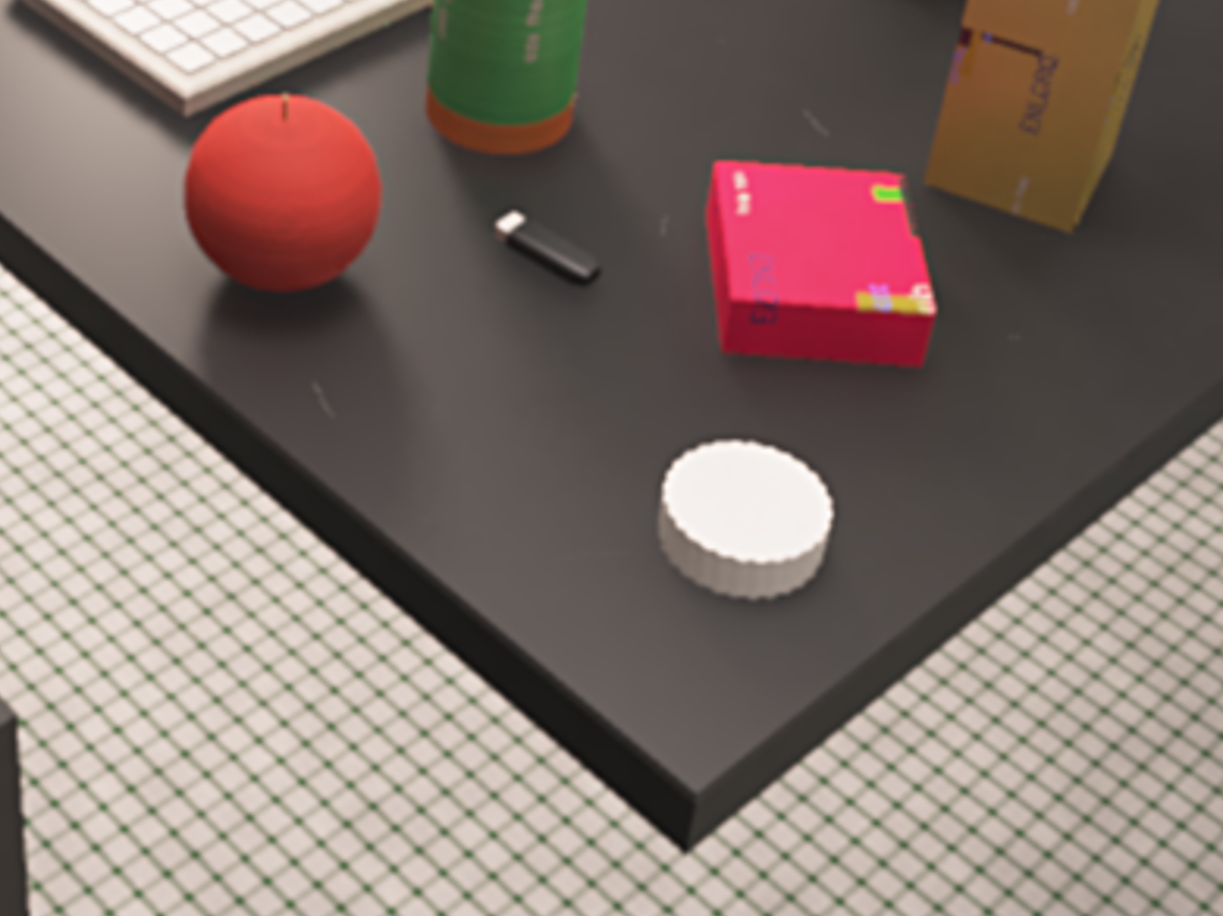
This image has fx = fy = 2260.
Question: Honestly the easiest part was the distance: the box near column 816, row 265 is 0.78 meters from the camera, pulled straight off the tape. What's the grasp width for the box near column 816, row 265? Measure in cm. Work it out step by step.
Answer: Depth ≈ 78.0 cm (your figure)
Endpoints: (713, 256), (922, 271)
Size in the image = √((922 − 713)² + (271 − 256)²) = 210 px
Real size = depth × size in the image ÷ focal length = 78.0 × 210 ÷ 2260 = 7.2 cm
